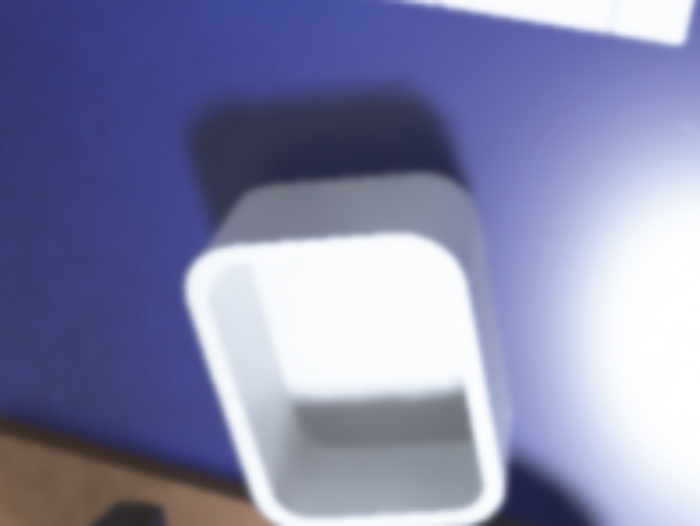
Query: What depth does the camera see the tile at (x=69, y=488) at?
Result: 36.8 cm.
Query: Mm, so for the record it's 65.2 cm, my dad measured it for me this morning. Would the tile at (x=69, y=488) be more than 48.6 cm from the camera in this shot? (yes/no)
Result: Yes.
